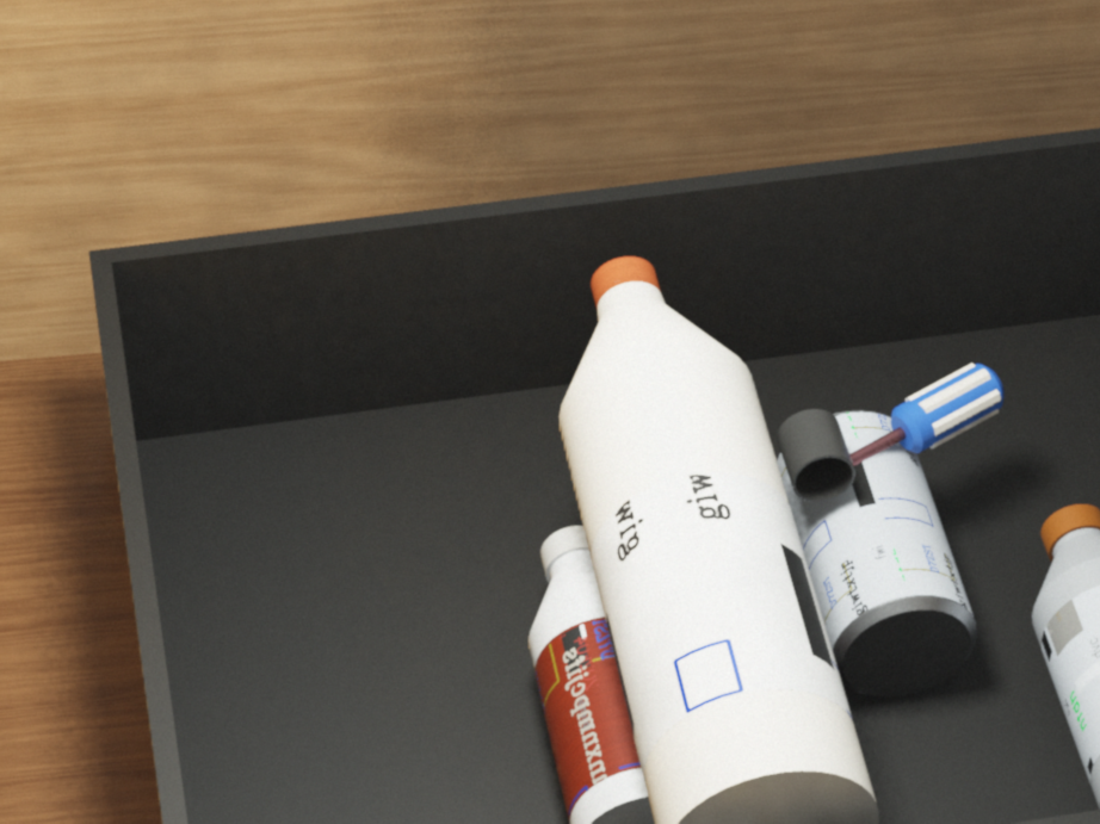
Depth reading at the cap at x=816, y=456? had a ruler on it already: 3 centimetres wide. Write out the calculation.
True size = 3.0 cm (your figure)
Edges: (785, 465), (846, 445)
Apparent size = sqrt((846 - 785)**2 + (465 - 445)**2) = 64 px
Focal length ~ 3590 px
Depth = focal length * true size / apparent size = 3590 * 3.0 / 64 = 168.3 cm
